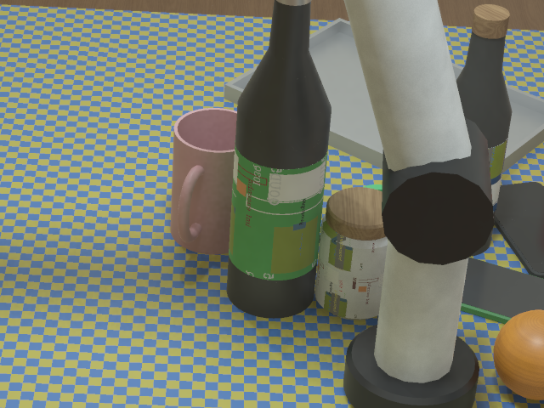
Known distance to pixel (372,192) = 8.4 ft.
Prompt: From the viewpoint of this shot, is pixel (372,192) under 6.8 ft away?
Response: no

